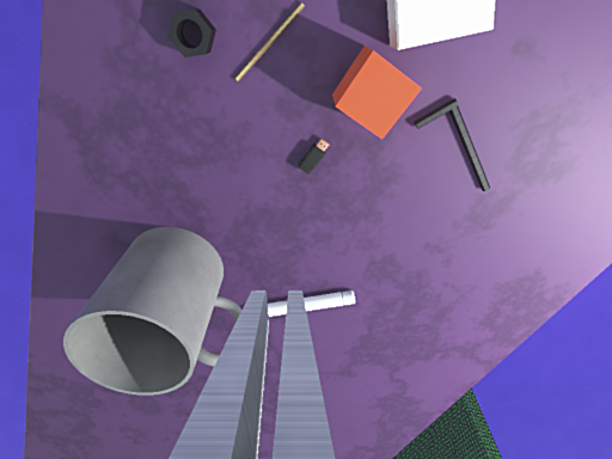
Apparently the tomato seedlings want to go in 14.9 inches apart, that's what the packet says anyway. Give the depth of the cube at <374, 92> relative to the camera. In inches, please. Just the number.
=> 8.8
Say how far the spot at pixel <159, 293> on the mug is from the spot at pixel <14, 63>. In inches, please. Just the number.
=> 42.8
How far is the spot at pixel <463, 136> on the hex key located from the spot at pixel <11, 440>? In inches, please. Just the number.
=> 106.8
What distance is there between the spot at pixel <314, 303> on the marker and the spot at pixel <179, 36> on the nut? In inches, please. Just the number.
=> 9.9
